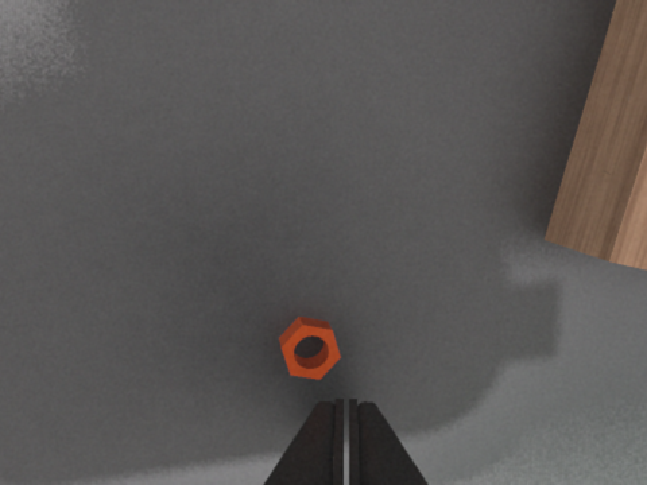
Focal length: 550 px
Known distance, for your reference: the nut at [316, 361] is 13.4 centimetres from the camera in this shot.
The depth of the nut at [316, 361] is 13.4 centimetres.
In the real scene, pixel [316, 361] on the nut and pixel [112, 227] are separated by 5.6 centimetres, point to point.
